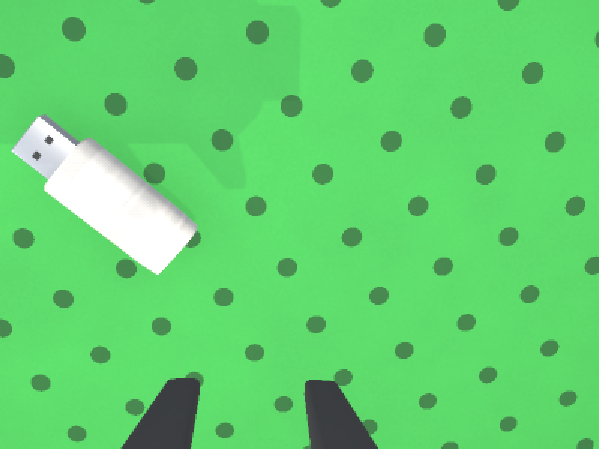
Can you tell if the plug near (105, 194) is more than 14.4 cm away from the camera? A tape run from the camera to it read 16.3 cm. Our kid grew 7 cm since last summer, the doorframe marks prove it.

yes

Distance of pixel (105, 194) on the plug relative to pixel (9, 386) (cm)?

10.1 cm

